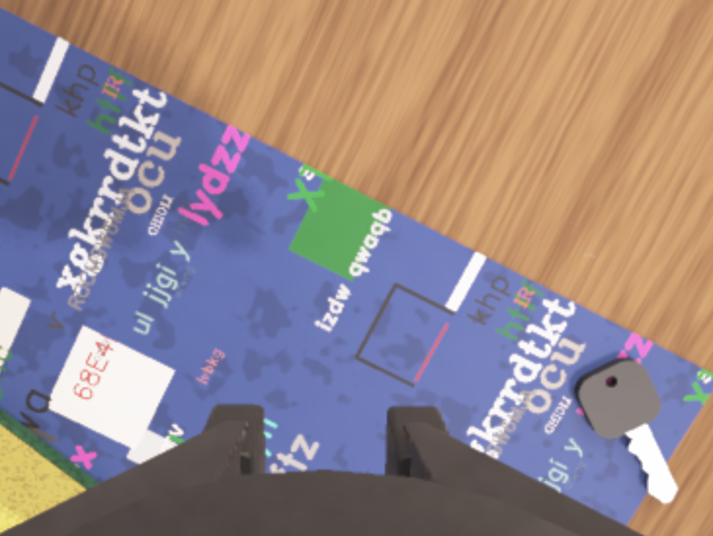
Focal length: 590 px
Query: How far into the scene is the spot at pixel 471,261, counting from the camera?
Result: It's 19.8 centimetres away.
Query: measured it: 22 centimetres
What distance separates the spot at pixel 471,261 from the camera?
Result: 22 centimetres from the camera.
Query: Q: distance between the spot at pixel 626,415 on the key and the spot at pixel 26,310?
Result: I get 22.7 centimetres.
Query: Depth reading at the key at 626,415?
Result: 22.9 centimetres.
